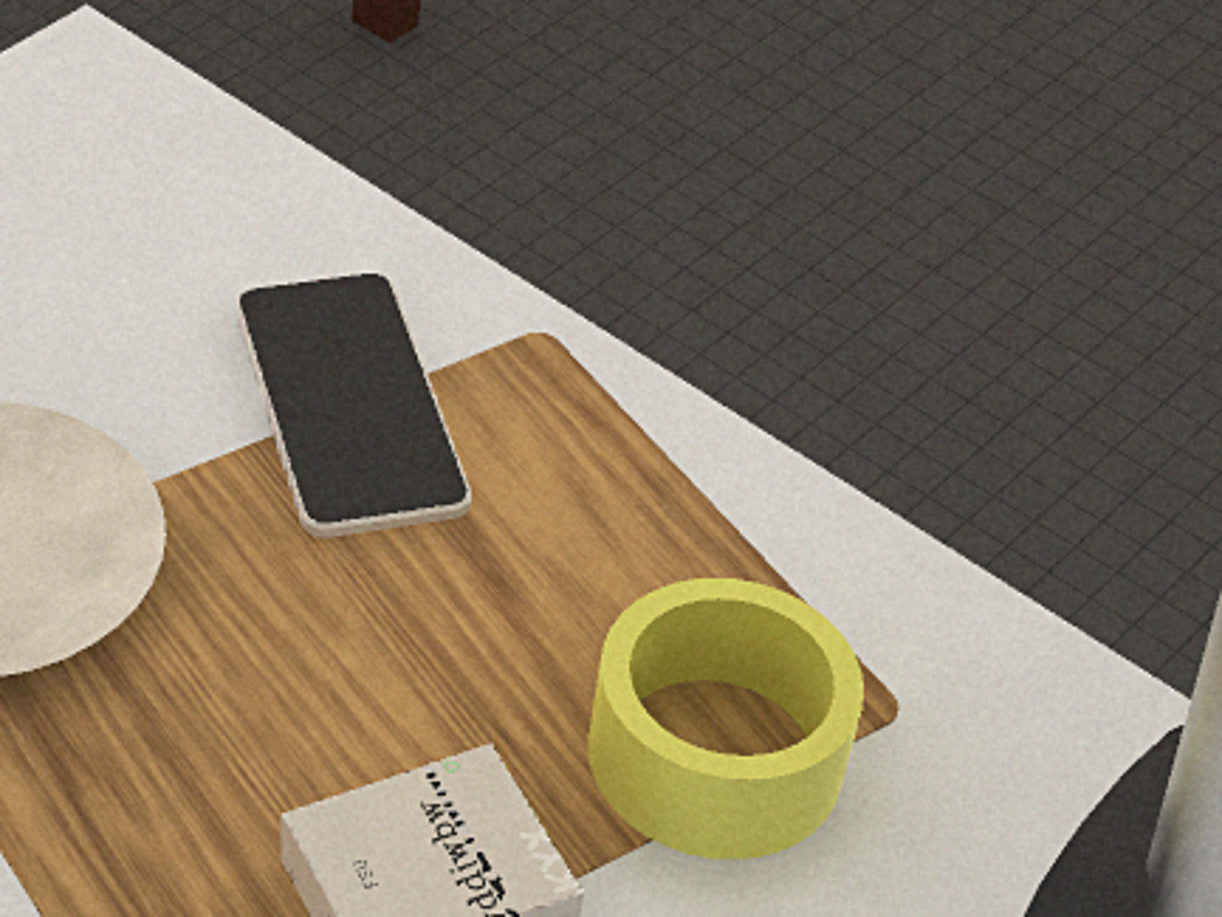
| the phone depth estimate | 118 cm |
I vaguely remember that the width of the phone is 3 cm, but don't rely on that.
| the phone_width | 7 cm |
